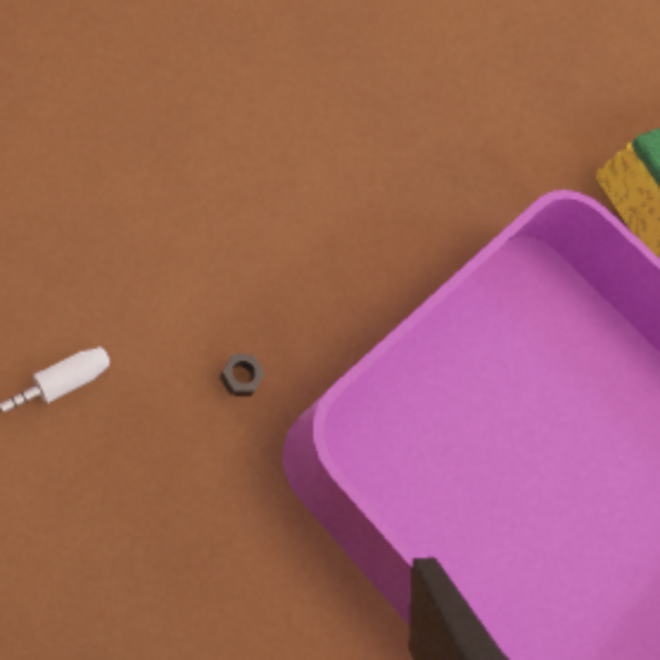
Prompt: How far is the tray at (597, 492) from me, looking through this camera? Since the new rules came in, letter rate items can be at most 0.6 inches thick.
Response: Around 13.2 inches.

